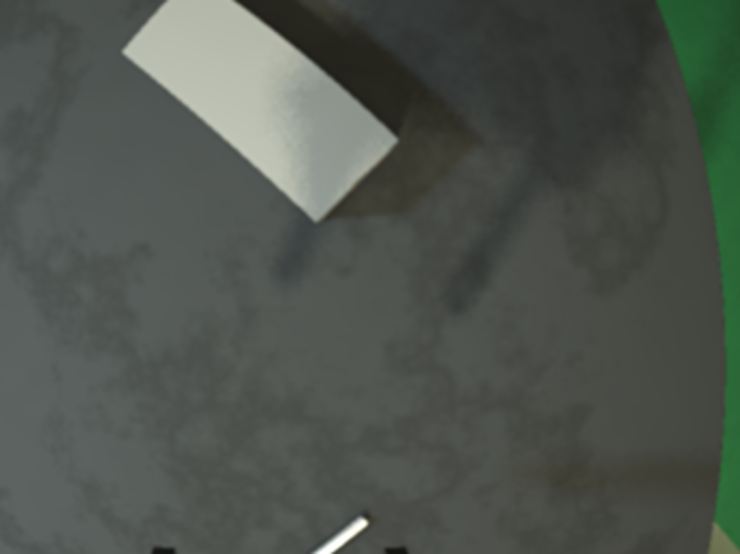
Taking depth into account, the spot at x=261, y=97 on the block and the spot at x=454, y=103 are 6.8cm apart.
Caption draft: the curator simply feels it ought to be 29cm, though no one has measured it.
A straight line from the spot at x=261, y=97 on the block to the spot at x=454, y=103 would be 6.8cm long.
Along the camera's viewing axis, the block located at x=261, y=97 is 15.2cm out.
